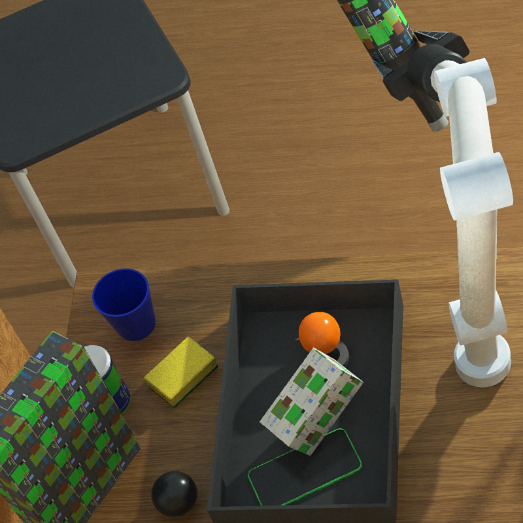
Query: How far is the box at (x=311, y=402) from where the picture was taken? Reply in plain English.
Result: About 2.03 metres.
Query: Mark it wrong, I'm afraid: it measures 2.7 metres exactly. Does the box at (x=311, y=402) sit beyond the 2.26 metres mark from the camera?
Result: Yes
